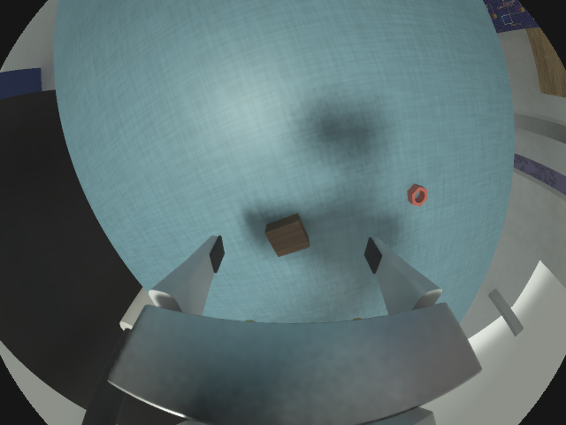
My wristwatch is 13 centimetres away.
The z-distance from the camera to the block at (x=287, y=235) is 15 centimetres.
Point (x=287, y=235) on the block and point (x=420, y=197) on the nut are 12 centimetres apart.
